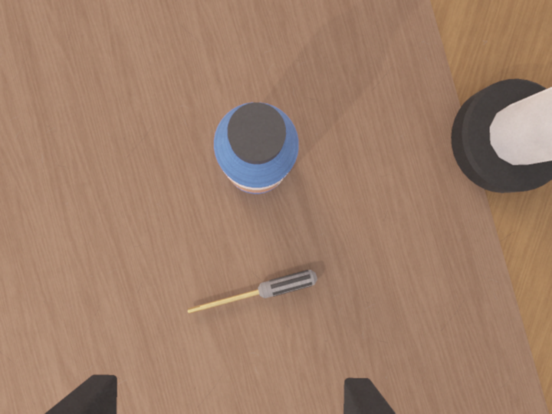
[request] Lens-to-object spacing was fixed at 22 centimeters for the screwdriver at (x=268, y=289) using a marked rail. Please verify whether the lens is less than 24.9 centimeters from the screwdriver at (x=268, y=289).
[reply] Yes.
